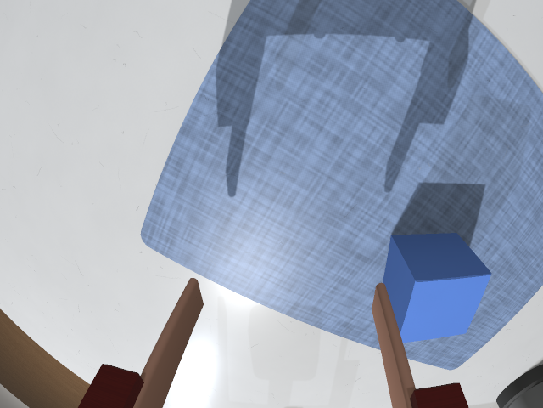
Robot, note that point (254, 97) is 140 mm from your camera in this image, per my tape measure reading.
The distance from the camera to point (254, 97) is 140 mm.
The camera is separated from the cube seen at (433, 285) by 122 mm.
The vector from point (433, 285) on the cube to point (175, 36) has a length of 180 mm.
